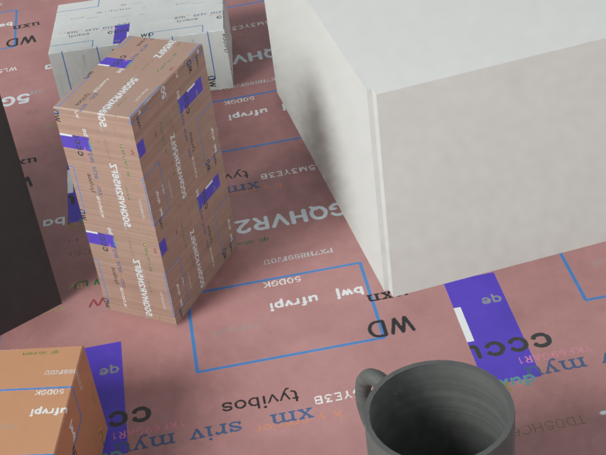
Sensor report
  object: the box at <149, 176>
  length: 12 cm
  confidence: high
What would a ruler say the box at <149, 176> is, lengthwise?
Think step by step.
Real size = 12.0 cm (as stated)
So the length is 12.0 cm.
